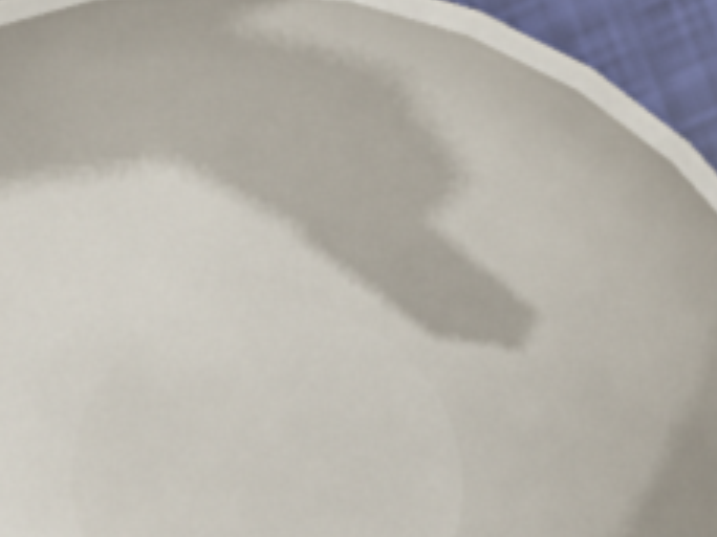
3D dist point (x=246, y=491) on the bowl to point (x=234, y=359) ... 2.6 centimetres
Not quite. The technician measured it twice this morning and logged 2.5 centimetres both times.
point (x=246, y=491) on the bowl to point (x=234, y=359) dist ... 2.5 centimetres
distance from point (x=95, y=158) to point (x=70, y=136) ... 0.6 centimetres
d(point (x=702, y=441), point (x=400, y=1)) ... 8.7 centimetres
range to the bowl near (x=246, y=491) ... 20.9 centimetres
